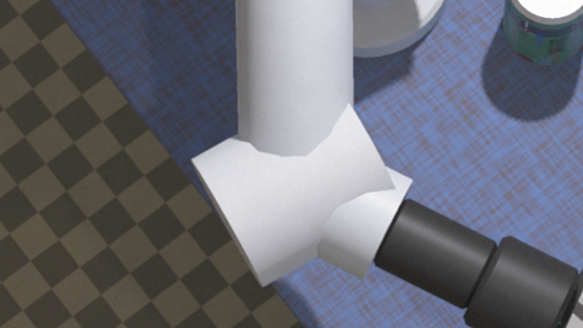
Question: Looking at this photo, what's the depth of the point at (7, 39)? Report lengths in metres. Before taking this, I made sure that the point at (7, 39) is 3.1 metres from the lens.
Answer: 3.1 metres

